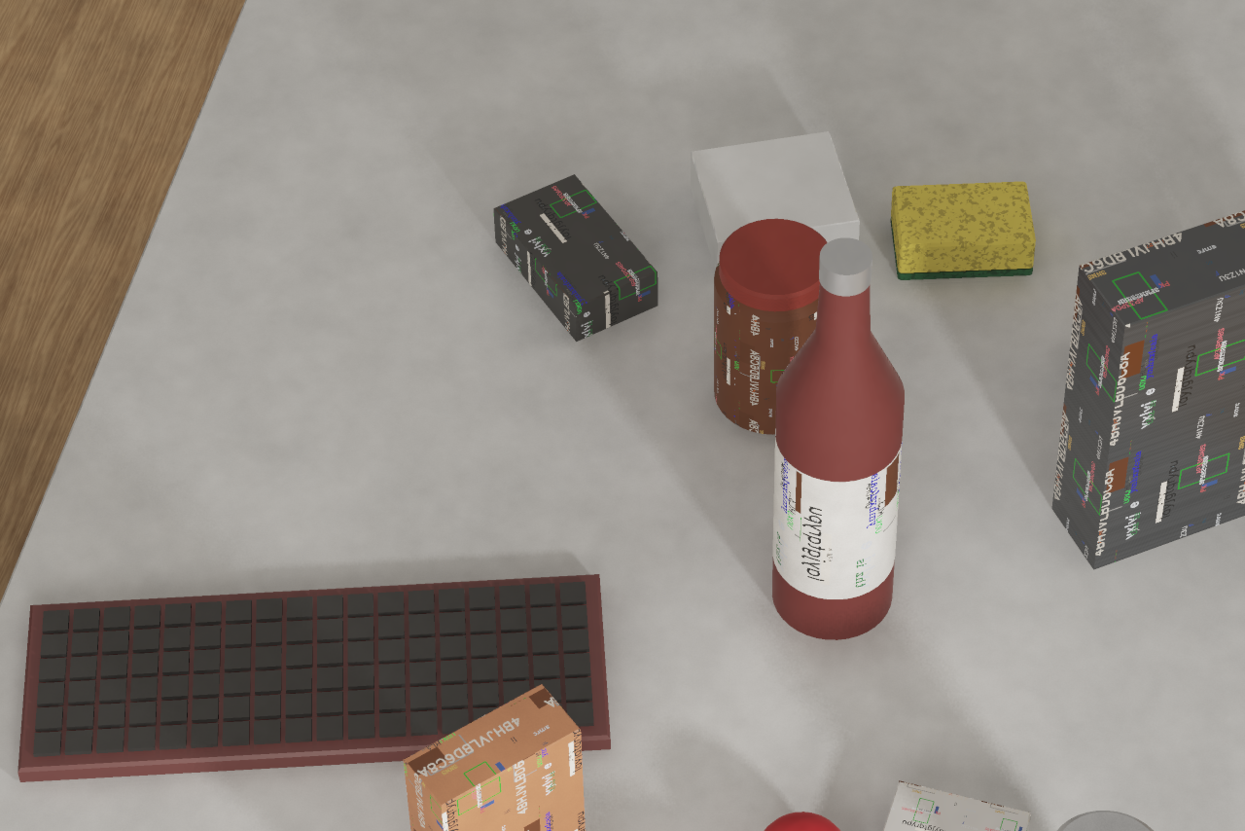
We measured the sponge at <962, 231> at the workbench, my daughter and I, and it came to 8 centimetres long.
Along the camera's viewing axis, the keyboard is 179 centimetres out.
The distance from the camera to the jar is 184 centimetres.
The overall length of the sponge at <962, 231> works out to 8 centimetres.
